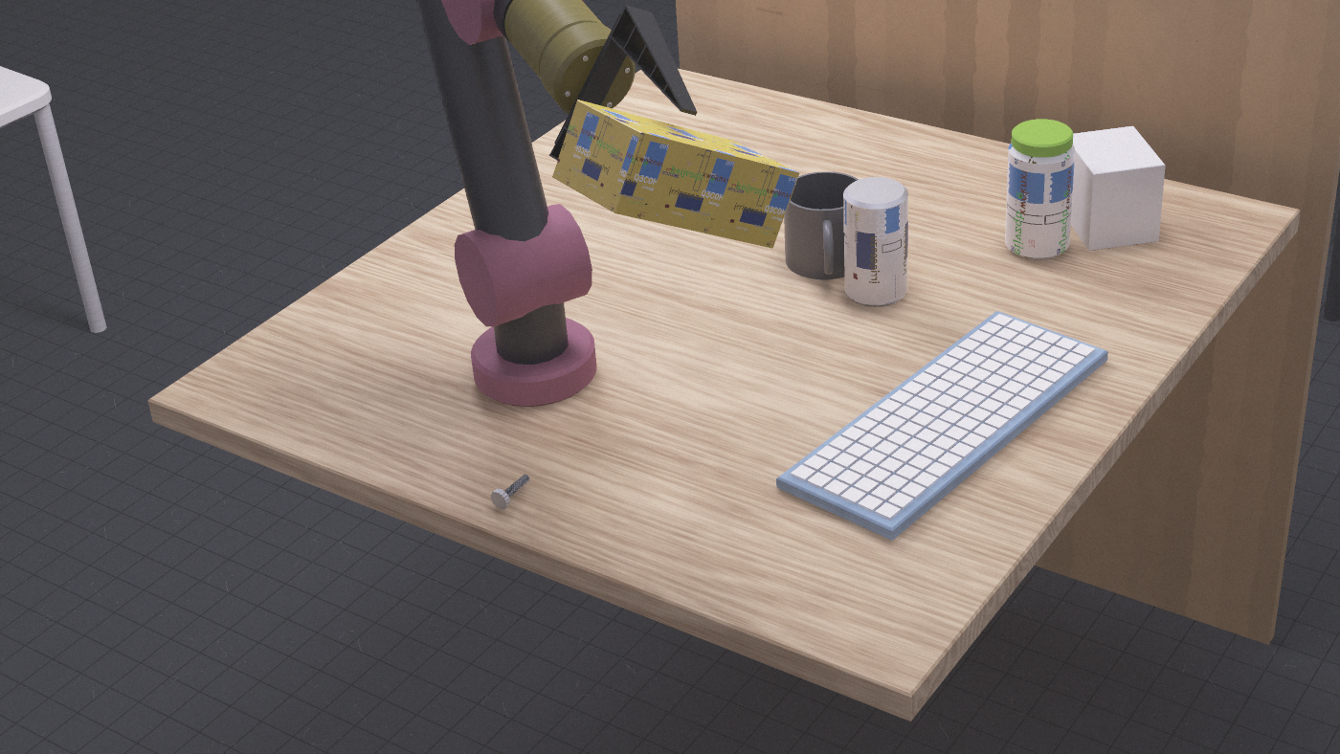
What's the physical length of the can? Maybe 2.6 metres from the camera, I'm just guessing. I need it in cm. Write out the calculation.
Depth ~ 203.7 cm
Endpoints: (875, 177), (875, 306)
Size in the image = 306 - 177 = 129 px
Focal length ~ 1980 px
Actual size = depth * size in the image / focal length = 203.7 * 129 / 1980 = 13.3 cm
